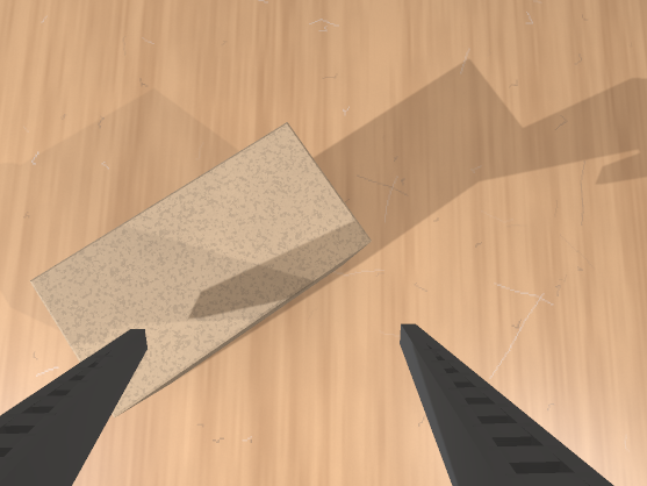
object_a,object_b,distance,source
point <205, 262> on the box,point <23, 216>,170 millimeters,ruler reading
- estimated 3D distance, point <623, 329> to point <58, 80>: 429 millimeters
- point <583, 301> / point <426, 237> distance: 118 millimeters
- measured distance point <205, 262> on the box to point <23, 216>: 170 millimeters
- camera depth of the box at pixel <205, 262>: 184 millimeters
